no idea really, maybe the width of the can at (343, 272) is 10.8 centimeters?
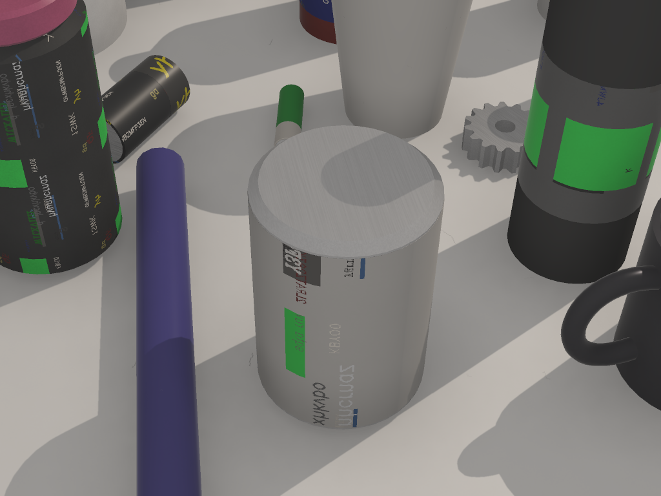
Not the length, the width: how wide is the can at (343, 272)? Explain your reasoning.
Depth ≈ 40.1 cm
Edges: (252, 277), (434, 277)
Apparent size = 434 - 252 = 182 px
Focal length ≈ 1030 px
True size = depth × apparent size / focal length = 40.1 × 182 / 1030 = 7.1 cm
